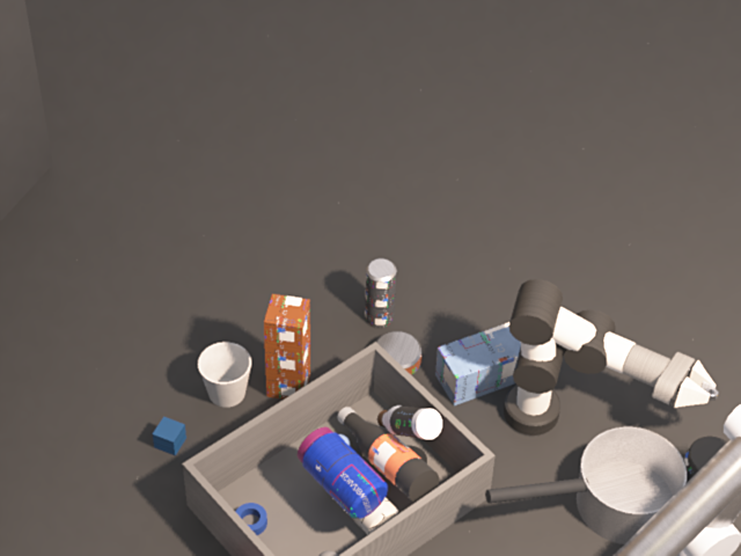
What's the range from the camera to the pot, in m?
2.81
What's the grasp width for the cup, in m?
0.08
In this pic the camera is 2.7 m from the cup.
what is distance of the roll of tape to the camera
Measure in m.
2.53
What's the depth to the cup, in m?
2.7
